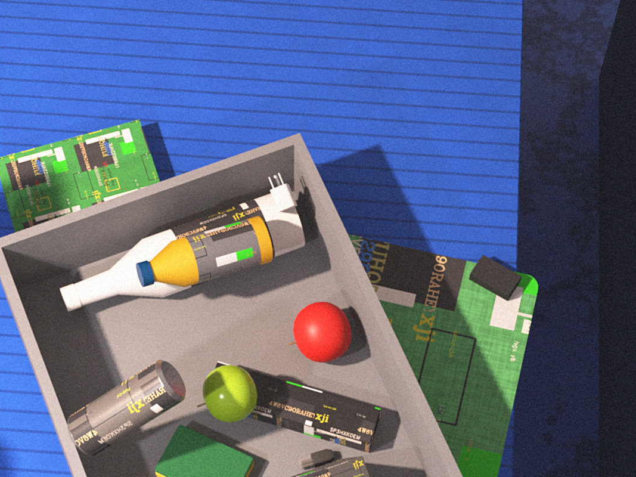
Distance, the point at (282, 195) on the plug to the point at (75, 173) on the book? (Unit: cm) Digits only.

29

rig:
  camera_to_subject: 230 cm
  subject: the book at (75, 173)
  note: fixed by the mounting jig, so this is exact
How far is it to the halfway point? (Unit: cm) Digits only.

115

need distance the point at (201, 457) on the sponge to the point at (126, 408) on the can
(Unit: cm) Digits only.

16

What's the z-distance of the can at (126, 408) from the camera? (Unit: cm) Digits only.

201

